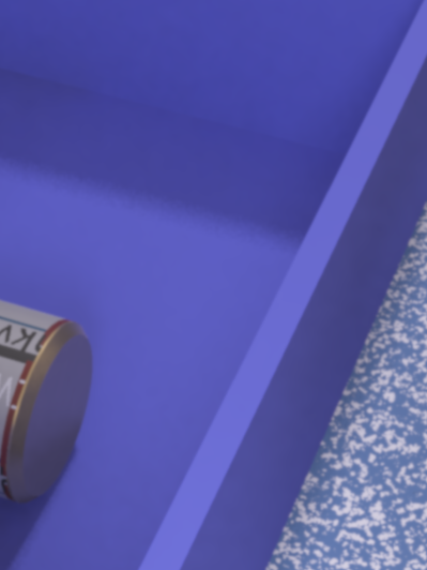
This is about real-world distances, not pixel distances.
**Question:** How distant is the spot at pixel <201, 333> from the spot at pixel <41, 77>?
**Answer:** 7.9 inches.

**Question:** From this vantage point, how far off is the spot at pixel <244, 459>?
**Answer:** 21.9 inches.

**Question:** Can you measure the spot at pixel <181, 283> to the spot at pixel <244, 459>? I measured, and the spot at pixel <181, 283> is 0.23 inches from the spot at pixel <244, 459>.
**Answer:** It looks closer to 8.5 inches, so I'd double-check that 0.23 inches.

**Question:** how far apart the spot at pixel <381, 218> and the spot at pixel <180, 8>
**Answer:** 6.9 inches.

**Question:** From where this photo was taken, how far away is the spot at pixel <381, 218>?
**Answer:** 27.3 inches.

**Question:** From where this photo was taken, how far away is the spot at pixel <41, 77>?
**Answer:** 34.1 inches.

